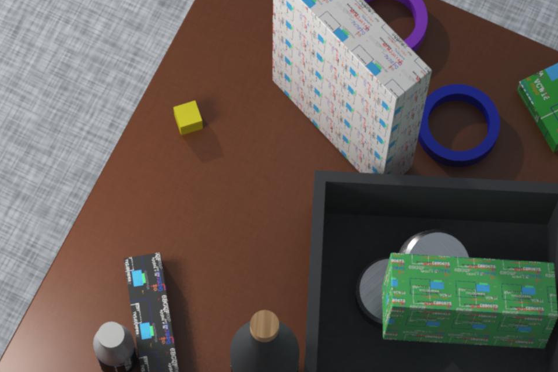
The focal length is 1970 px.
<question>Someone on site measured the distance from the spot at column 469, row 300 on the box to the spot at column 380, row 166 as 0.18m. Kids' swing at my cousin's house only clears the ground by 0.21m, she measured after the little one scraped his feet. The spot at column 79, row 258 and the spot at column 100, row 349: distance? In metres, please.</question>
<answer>0.14</answer>
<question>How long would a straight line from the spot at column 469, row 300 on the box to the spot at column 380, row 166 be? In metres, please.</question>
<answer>0.18</answer>
